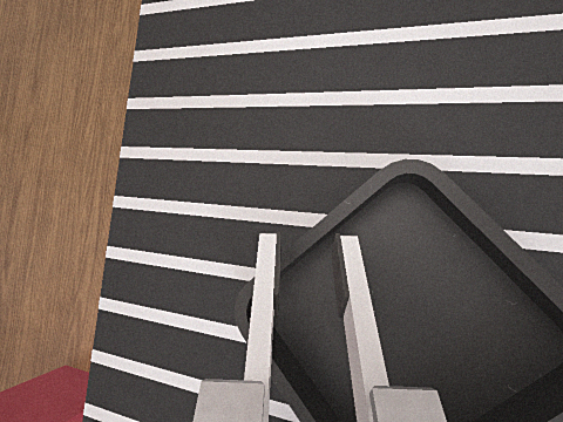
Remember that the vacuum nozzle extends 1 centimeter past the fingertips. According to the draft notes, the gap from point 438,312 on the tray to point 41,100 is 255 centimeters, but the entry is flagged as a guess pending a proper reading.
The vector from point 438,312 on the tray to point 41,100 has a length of 201 centimeters.
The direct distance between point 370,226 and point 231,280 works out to 9 centimeters.
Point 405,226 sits 16 centimeters from the camera.
